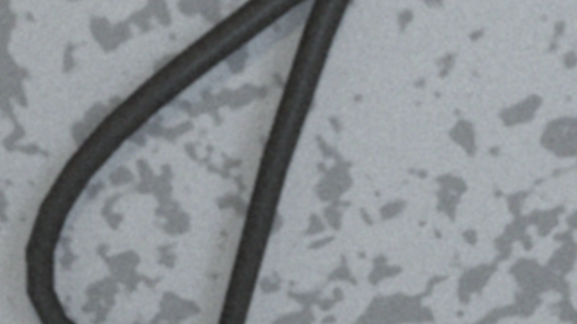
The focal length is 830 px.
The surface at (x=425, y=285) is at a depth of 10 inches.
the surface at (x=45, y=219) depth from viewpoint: 9 inches
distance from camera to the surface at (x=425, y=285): 10 inches
